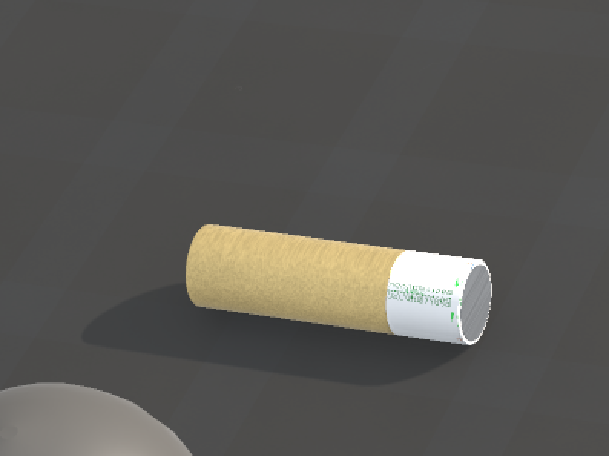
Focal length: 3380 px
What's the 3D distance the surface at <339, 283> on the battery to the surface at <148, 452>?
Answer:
102 millimetres
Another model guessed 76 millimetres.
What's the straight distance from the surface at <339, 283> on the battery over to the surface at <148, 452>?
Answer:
102 millimetres
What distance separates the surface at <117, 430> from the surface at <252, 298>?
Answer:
106 millimetres
